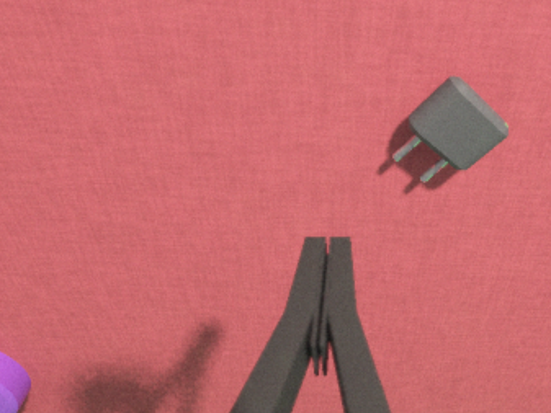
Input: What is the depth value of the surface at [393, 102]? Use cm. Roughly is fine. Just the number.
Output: 20
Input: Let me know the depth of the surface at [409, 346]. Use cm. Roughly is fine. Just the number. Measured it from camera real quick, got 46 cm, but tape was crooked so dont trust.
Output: 31
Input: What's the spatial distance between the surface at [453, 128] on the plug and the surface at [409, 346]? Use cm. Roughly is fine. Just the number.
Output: 19
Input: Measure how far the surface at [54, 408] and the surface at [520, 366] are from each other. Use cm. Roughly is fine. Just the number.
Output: 37
